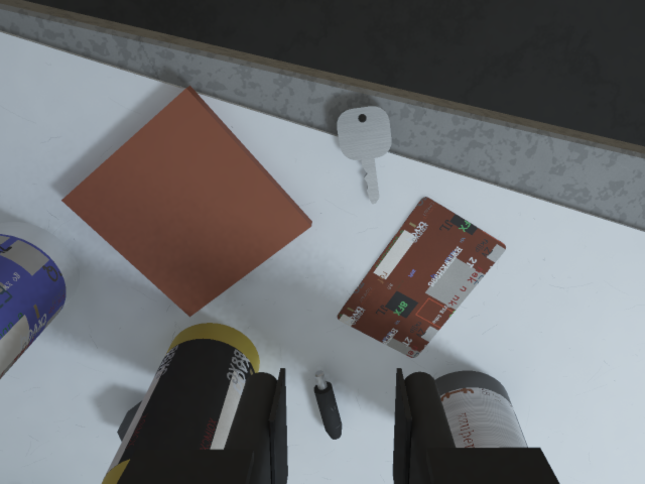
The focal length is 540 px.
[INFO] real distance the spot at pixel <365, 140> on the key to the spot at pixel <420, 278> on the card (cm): 8.2
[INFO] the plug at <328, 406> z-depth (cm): 31.6
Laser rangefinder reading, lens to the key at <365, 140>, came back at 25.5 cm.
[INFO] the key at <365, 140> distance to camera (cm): 25.5
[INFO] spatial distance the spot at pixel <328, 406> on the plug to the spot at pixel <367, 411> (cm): 2.9
